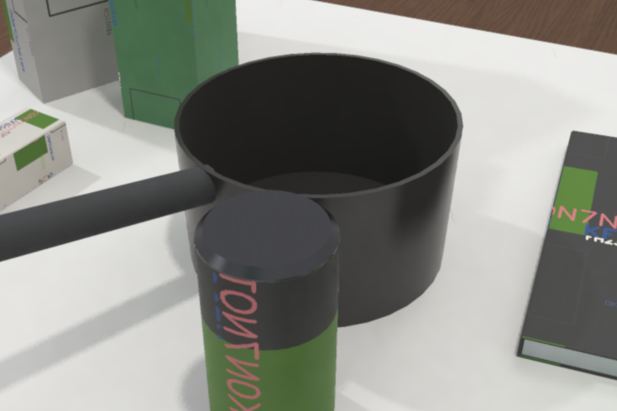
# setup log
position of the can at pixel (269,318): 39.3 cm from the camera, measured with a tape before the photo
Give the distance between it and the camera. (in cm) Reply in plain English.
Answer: Seen from the camera, the can at pixel (269,318) lies at a depth of 39.3 centimeters.
